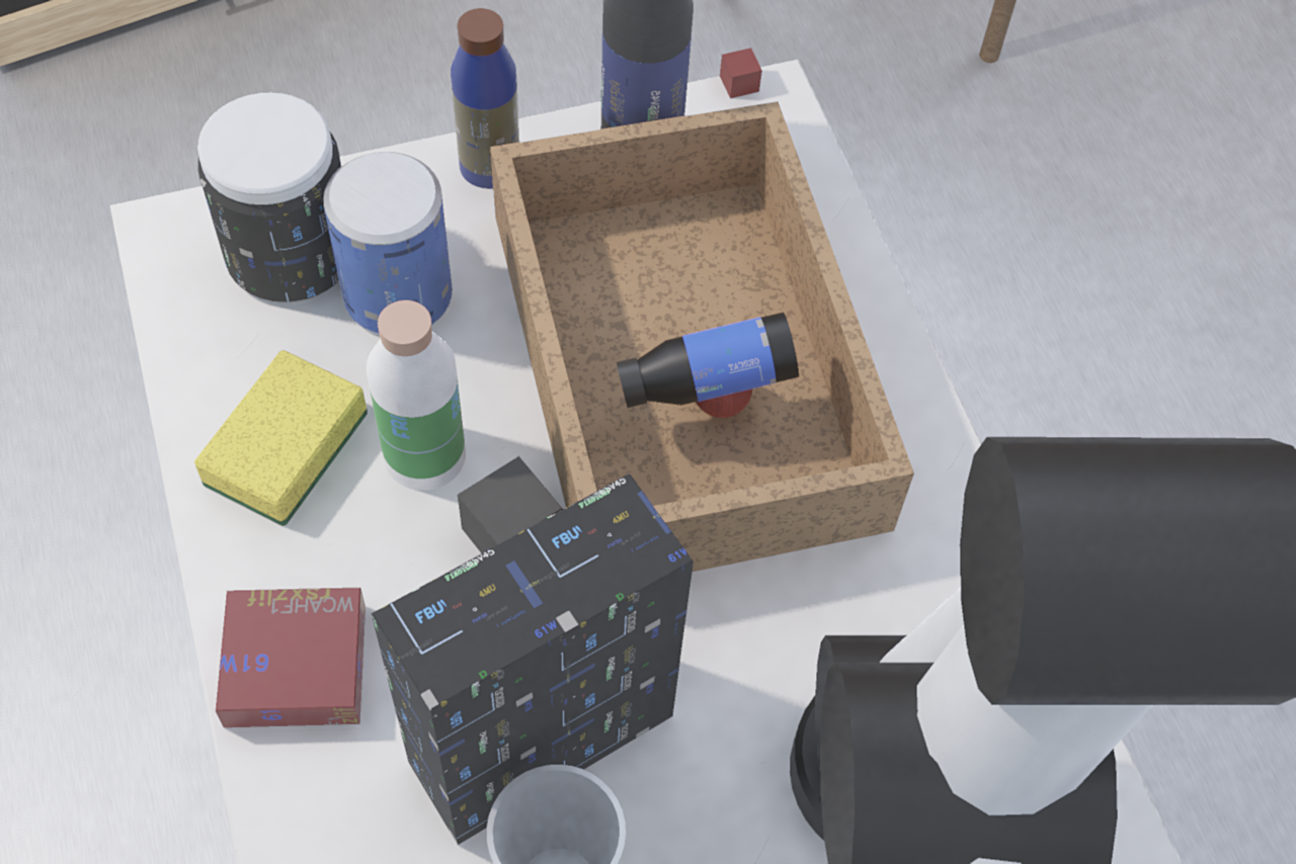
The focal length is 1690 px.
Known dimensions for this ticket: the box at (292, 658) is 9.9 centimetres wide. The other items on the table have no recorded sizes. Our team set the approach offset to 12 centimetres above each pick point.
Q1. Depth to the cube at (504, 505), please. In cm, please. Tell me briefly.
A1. 122 cm.

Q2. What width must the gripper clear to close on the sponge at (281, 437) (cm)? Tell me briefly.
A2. 8.3 cm wide.

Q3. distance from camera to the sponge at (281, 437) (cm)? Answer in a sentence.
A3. That's 126.4 cm.

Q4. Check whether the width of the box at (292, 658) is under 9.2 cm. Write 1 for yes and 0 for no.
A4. 0

